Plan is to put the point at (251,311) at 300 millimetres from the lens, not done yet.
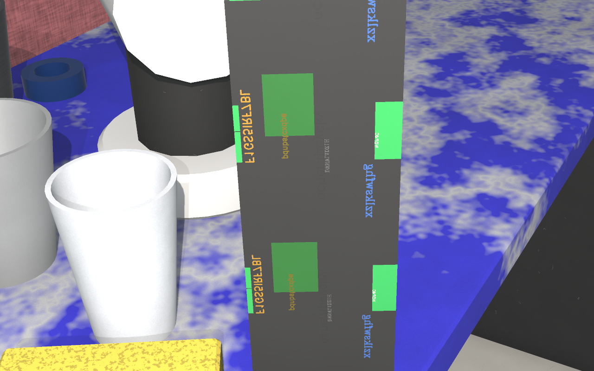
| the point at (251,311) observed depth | 415 millimetres. |
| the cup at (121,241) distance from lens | 424 millimetres. |
